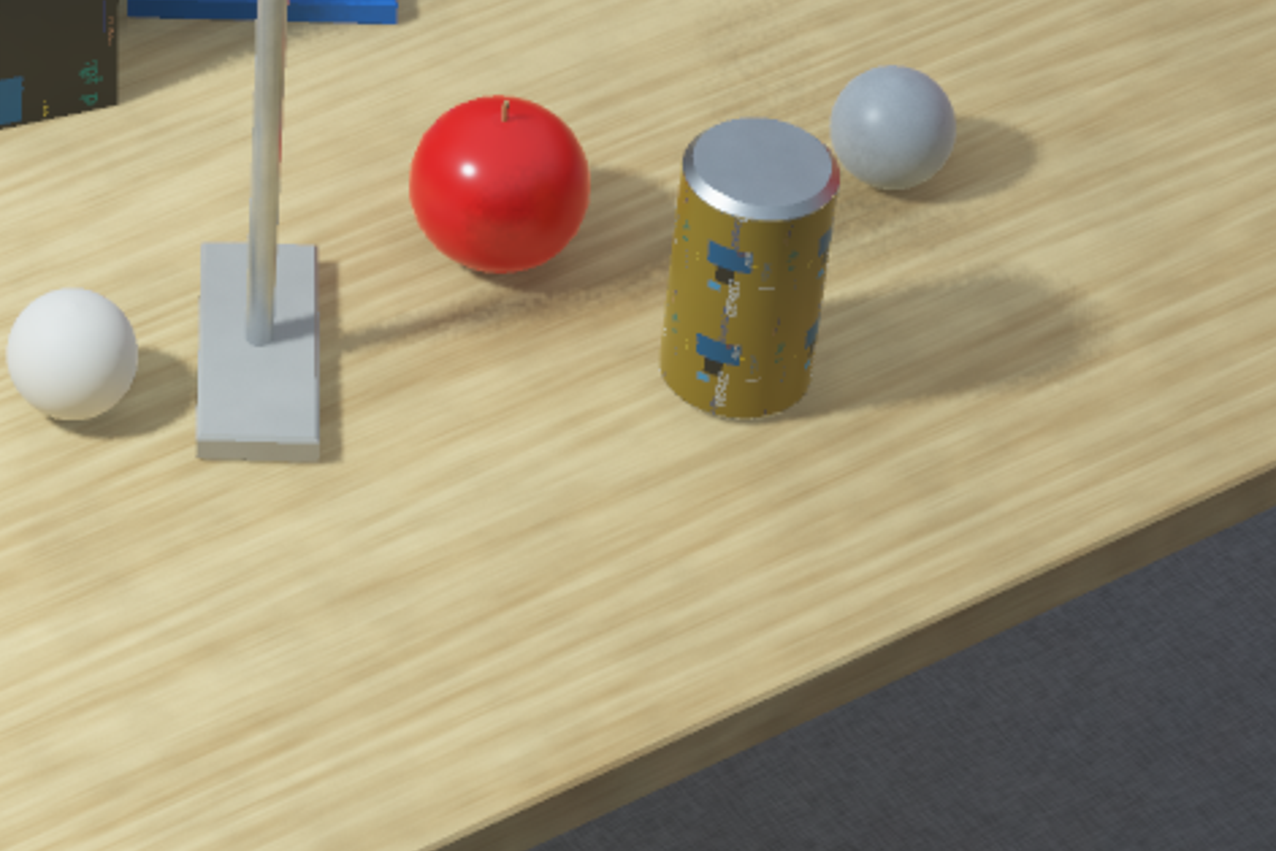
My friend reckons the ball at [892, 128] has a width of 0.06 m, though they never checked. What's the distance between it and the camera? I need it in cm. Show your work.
True size ≈ 5.5 cm
Edges: (830, 127), (954, 127)
Apparent size = 954 − 830 = 124 px
Focal length ≈ 4490 px
Depth = focal length × true size / apparent size = 4490 × 5.5 / 124 = 199.2 cm
